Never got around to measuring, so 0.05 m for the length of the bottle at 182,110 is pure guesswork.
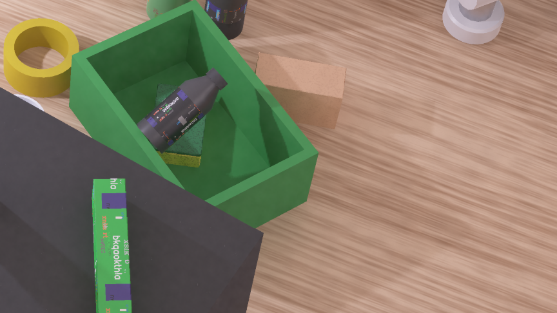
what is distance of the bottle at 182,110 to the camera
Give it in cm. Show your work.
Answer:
Actual span: about 12.7 cm
Endpoints: (149, 139), (221, 75)
Apparent span = sqrt((221 - 149)^2 + (139 - 75)^2) = 96 px
Focal length: about 1860 px
Distance = focal length * actual span / apparent span = 1860 * 12.7 / 96 = 246.1 cm
